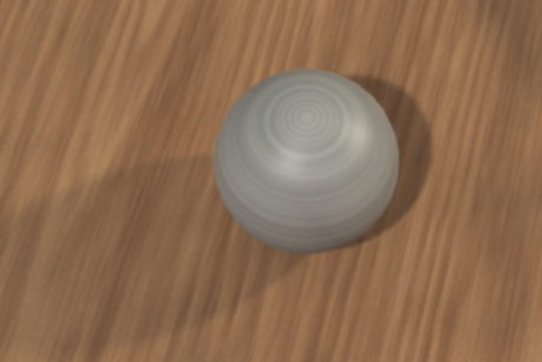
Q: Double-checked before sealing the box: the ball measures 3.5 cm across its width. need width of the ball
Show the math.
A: Real size ~ 3.5 cm (given)
So the width is 3.5 cm.
